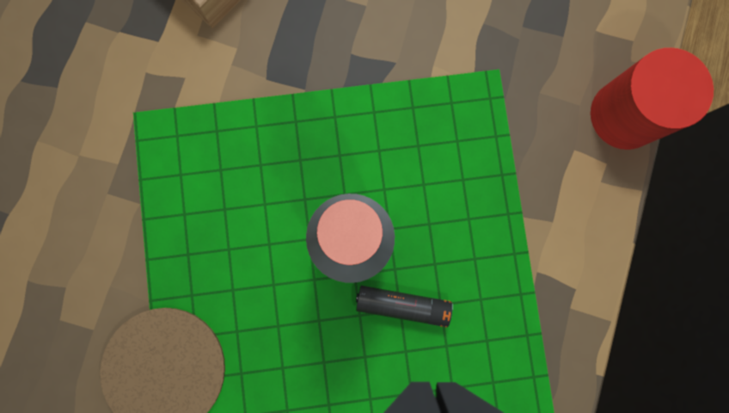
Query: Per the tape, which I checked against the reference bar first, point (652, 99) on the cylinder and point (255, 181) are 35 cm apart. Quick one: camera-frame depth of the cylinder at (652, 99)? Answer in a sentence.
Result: Relative to the camera, the cylinder at (652, 99) sits at a depth of 46.6 cm.
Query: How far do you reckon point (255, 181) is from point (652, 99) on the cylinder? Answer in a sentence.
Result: The 3D distance between point (652, 99) on the cylinder and point (255, 181) comes to 35 cm.
